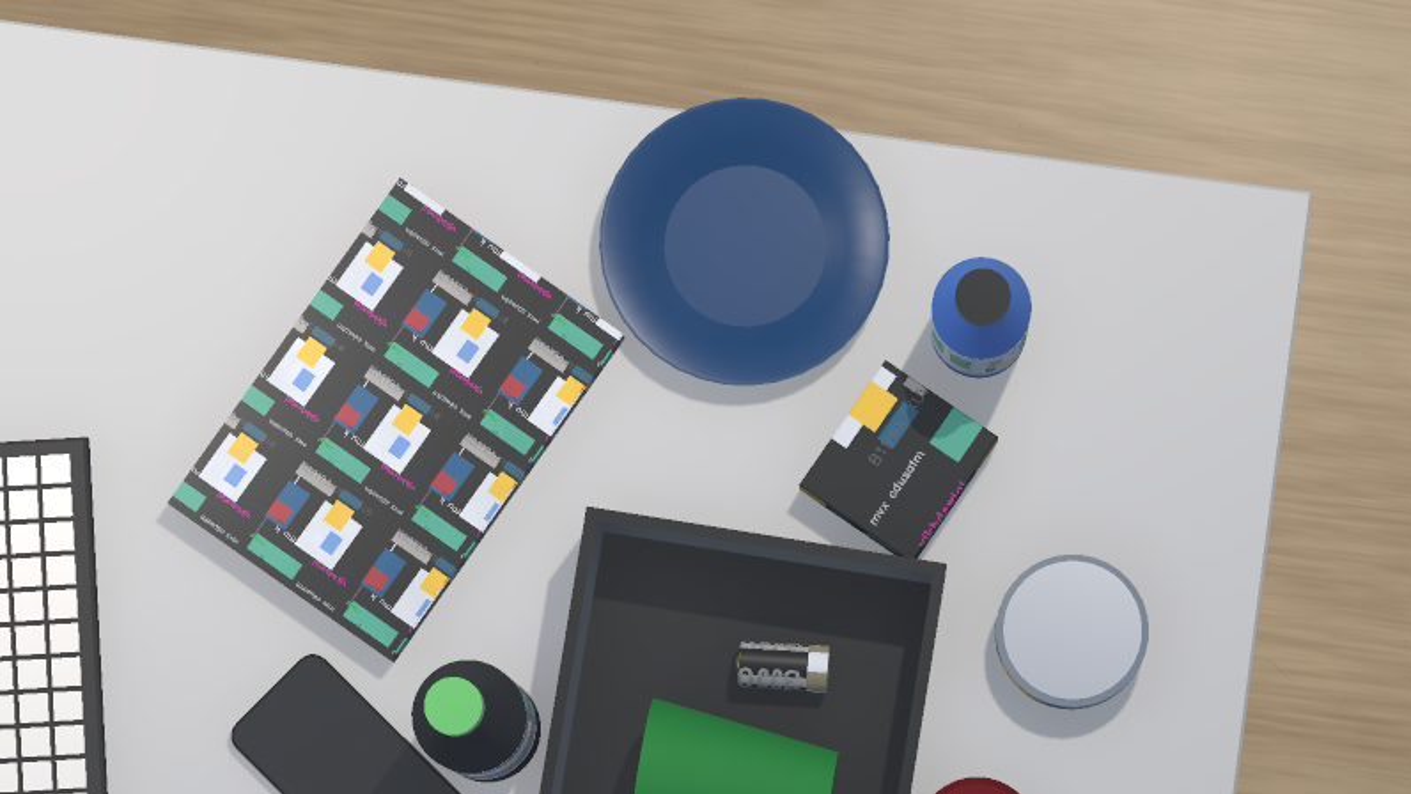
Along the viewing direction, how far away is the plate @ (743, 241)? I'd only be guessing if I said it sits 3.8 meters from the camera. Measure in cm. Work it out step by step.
True span ~ 16.1 cm
Edge pixels: (643, 343), (846, 140)
Span in pixels = sqrt((846 - 643)**2 + (343 - 140)**2) = 287 px
Focal length ~ 5260 px
Depth = focal length * true span / span in pixels = 5260 * 16.1 / 287 = 295.1 cm
